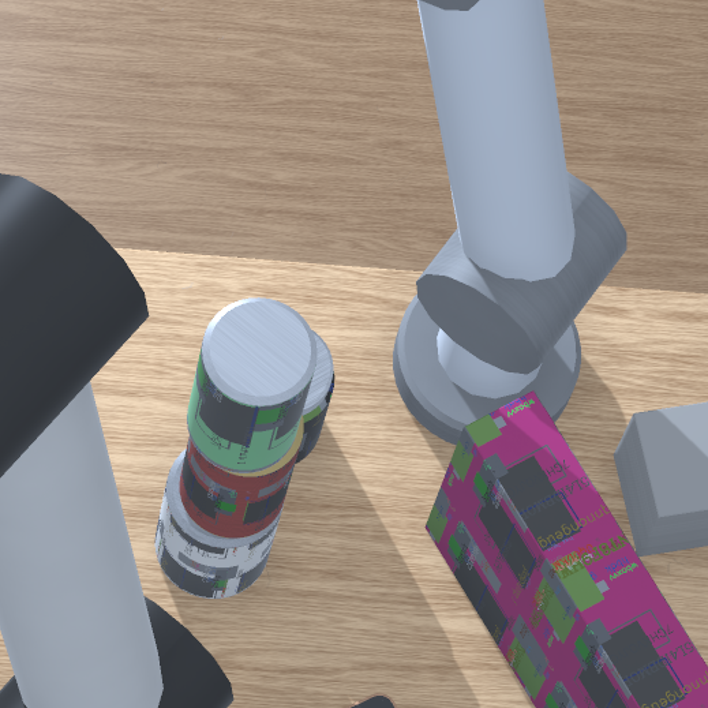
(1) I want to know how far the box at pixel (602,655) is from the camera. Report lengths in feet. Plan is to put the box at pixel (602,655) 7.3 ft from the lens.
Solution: The camera is 8.6 ft from the box at pixel (602,655).
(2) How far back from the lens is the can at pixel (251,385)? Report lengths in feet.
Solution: Around 8.1 ft.
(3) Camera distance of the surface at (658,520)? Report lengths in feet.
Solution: 9.1 ft.
